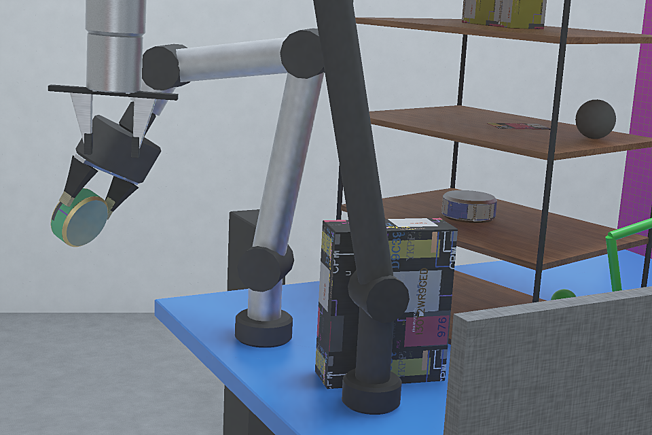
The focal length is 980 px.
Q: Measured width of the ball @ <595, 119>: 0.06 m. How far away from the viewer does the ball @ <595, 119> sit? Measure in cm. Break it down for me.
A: Physical size = 6.0 cm, as given
Edges: (575, 118), (615, 118)
Apparent size = 615 - 575 = 40 px
Distance = focal length × physical size / apparent size = 980 × 6.0 / 40 = 147.0 cm
